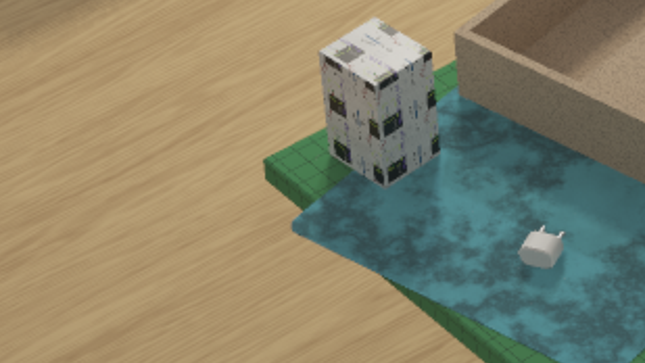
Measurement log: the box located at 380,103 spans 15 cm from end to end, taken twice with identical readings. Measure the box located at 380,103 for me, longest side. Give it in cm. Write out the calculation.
Real size ≈ 15.0 cm (your figure)
So the length is 15.0 cm.
